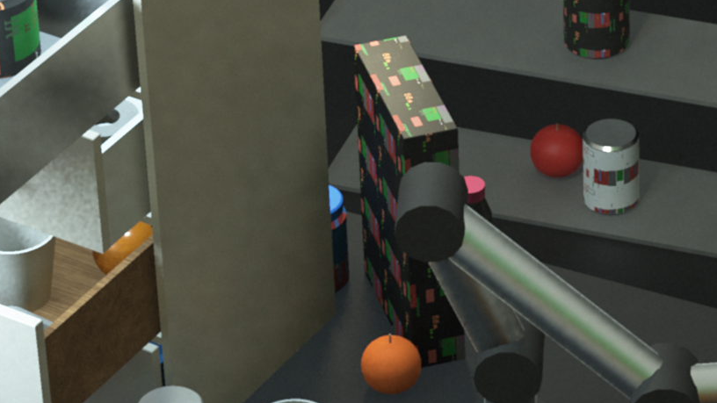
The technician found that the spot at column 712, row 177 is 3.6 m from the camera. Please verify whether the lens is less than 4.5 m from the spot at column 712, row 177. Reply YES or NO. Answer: YES
